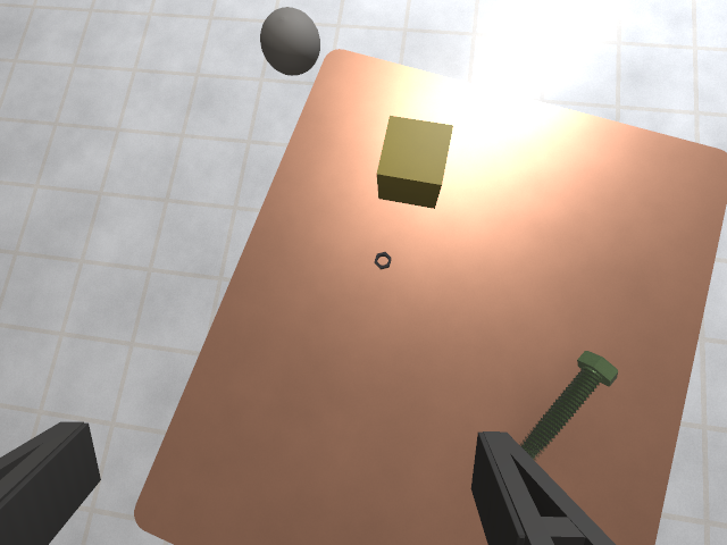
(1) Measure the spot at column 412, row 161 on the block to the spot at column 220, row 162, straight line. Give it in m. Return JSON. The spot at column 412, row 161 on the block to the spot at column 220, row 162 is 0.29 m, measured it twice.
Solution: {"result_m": 0.29}
